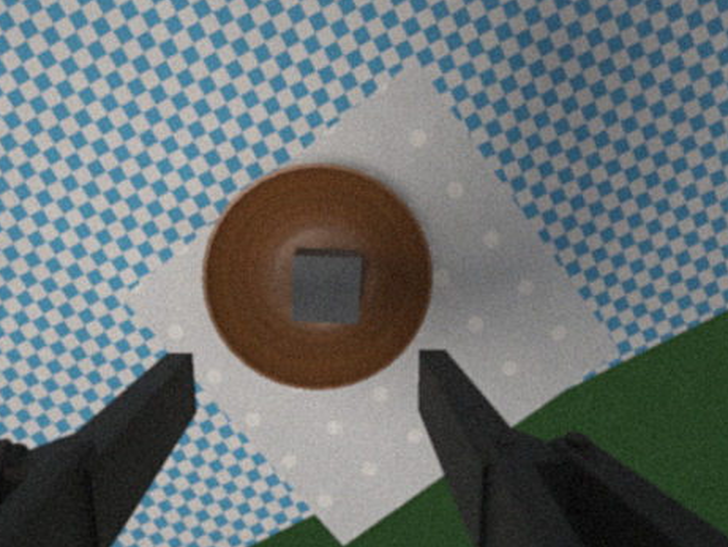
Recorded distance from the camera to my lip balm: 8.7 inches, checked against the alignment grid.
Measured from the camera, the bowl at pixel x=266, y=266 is 14.6 inches away.
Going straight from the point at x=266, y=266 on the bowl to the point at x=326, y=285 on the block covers 2.7 inches.
